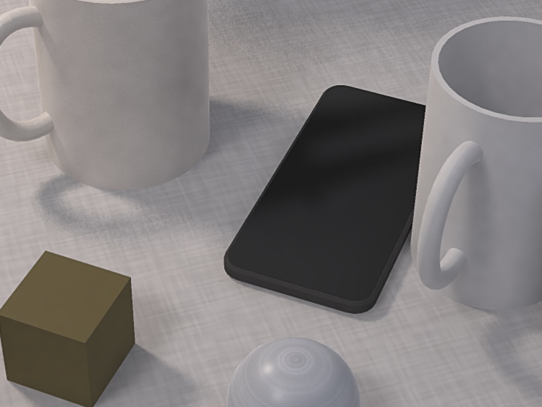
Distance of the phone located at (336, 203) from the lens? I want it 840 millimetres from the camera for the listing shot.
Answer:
Approximately 703 millimetres
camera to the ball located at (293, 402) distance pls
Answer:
Approximately 555 millimetres
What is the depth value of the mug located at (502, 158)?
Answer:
Approximately 602 millimetres
